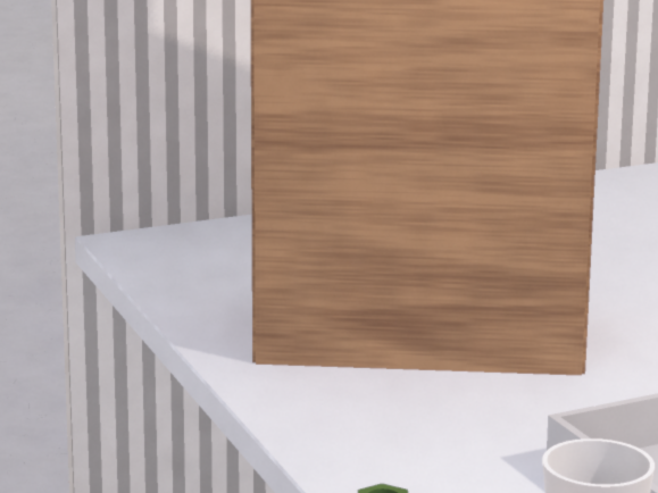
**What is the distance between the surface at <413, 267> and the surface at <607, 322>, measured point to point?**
0.24 meters

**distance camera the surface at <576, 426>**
1.81 meters

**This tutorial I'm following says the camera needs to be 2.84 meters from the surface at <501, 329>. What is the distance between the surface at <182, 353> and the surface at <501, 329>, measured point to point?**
0.29 meters

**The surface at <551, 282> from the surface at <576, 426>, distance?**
0.19 meters

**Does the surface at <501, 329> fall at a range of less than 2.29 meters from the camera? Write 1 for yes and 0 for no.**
1

